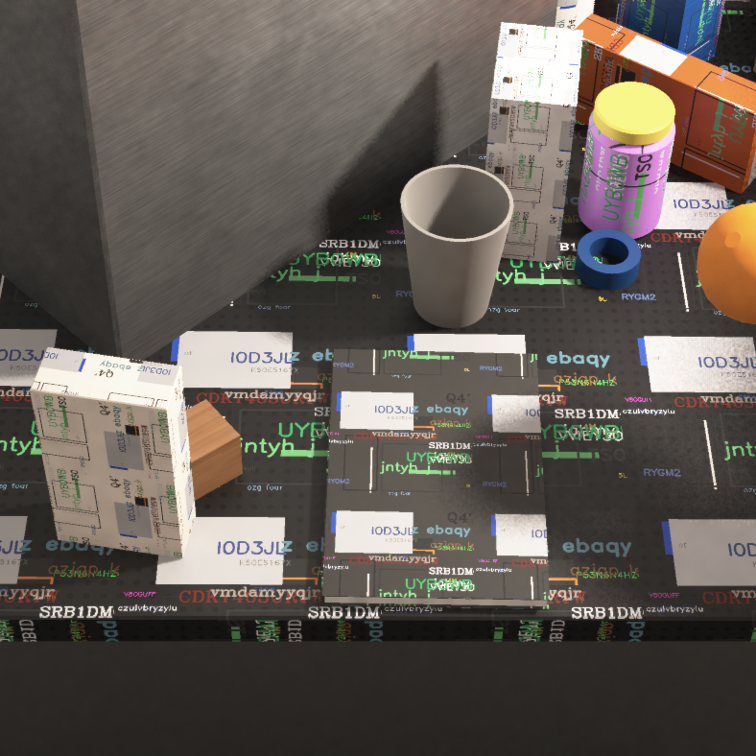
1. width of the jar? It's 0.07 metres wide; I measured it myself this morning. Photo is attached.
0.07 metres
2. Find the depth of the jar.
1.51 metres
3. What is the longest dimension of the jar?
0.13 metres
